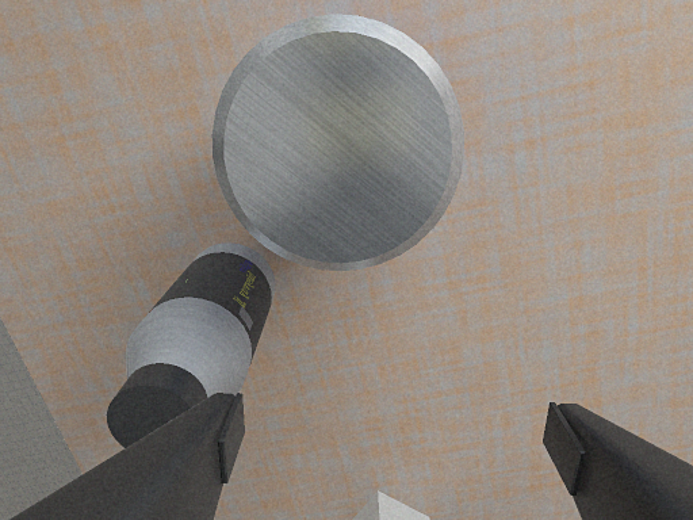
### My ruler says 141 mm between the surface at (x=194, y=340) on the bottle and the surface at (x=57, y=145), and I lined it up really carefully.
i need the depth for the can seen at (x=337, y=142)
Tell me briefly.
The depth is 122 mm.

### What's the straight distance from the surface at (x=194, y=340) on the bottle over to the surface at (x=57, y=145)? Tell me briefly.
141 mm

